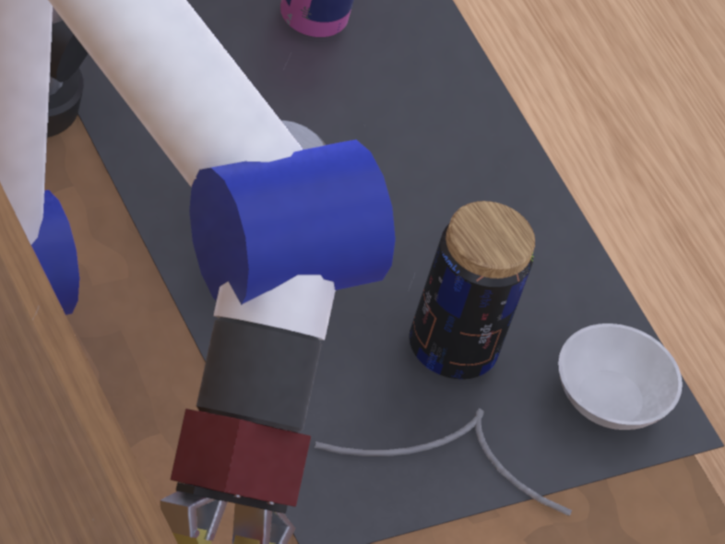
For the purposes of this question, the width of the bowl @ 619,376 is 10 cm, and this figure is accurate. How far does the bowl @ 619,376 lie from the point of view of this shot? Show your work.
True size ≈ 10.0 cm (as stated)
Endpoints: (560, 376), (681, 376)
Size in the image = 681 - 560 = 121 px
Focal length ≈ 3440 px
Depth = focal length × true size / size in the image = 3440 × 10.0 / 121 = 284.3 cm
